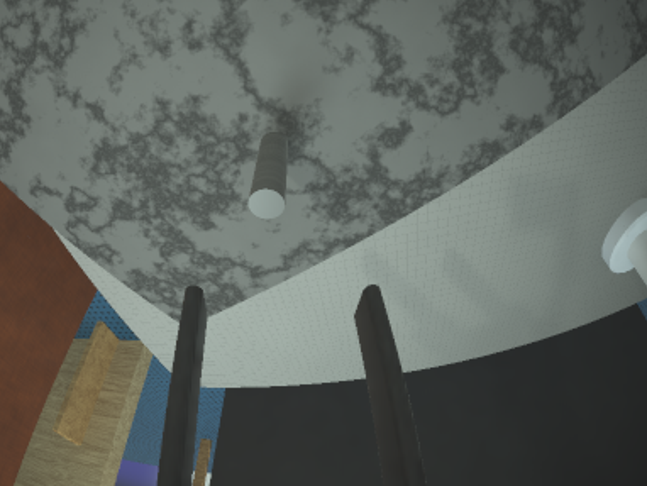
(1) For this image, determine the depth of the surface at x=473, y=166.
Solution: 9.4 inches
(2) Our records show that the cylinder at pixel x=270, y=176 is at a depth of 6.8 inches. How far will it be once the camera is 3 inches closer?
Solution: 3.8 inches
